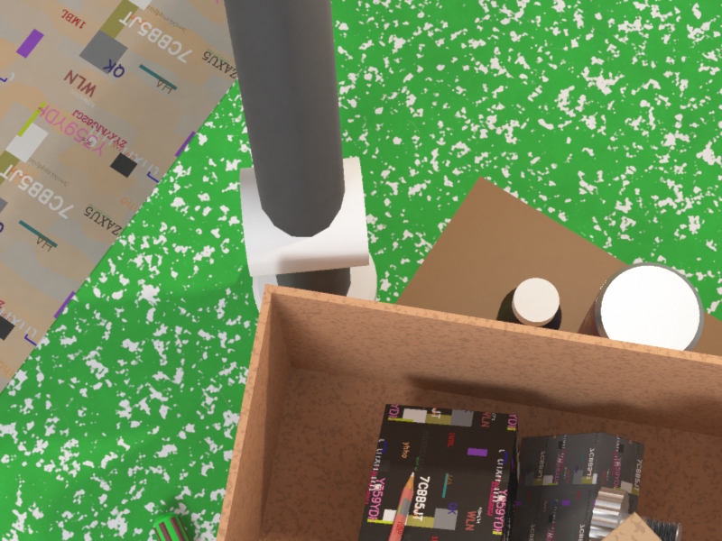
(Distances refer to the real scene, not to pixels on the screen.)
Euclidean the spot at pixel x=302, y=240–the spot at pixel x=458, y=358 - 14.5 cm
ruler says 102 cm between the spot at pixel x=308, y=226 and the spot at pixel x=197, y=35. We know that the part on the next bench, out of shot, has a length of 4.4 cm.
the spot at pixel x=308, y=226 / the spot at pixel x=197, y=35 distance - 102 cm
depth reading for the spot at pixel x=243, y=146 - 117.3 cm
